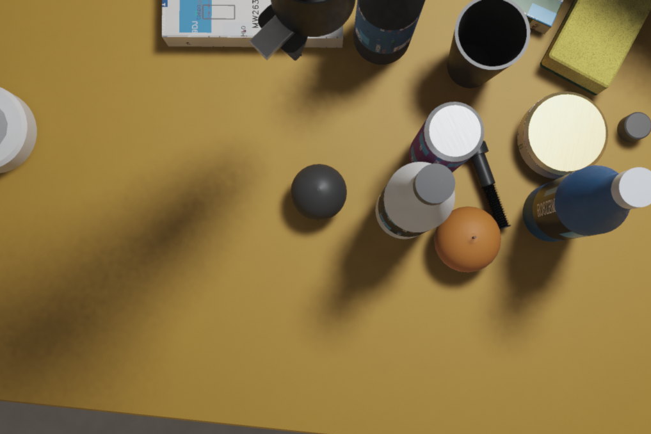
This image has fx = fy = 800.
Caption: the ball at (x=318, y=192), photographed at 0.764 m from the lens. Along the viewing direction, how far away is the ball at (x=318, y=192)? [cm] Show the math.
Distance from the camera = 76.4 cm, as given
So the depth is 76.4 cm.
